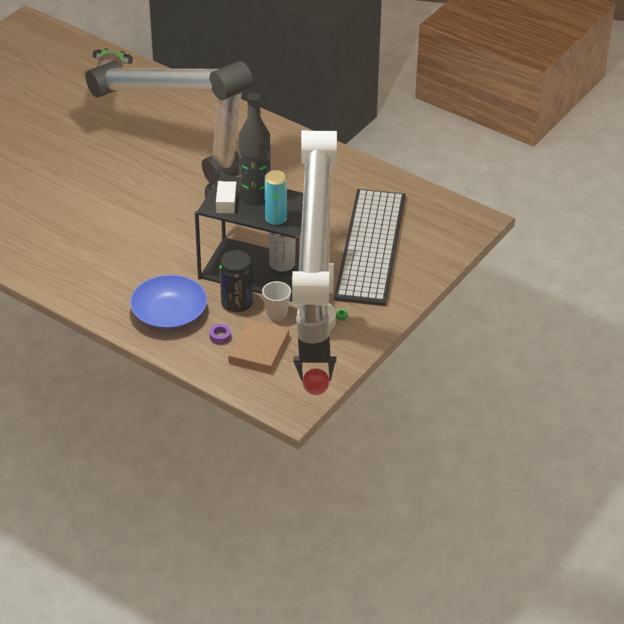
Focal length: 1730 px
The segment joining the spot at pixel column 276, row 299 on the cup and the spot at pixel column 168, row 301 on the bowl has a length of 0.27 metres.
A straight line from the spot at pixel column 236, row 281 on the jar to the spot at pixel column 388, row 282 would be 0.4 metres long.
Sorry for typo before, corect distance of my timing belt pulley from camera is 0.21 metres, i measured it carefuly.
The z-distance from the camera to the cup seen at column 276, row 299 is 4.28 metres.
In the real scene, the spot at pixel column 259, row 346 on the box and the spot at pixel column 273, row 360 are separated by 0.06 metres, point to point.
